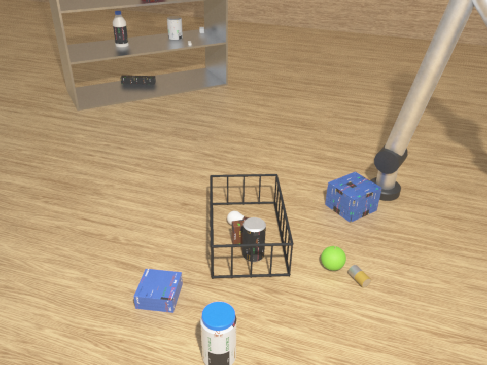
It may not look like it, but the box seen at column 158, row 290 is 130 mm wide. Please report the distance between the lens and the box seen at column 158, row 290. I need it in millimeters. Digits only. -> 1416
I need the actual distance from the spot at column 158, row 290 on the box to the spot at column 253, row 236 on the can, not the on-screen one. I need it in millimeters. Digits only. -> 350
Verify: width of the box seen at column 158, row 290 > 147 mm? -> nope
